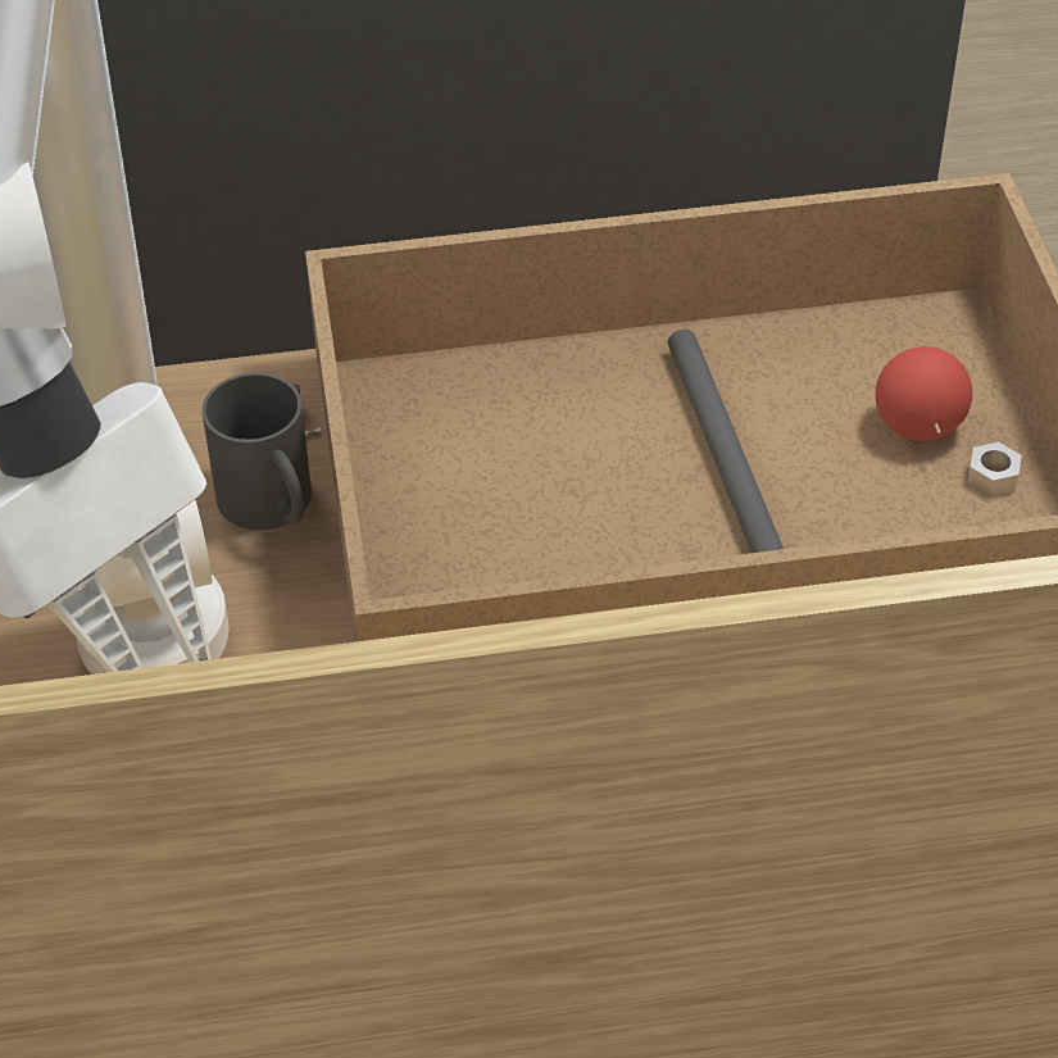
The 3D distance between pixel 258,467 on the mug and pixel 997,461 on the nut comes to 60 centimeters.
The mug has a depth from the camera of 178 centimeters.
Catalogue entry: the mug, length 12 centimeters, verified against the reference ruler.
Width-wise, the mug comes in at 7 centimeters.
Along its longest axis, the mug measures 12 centimeters.
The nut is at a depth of 177 centimeters.
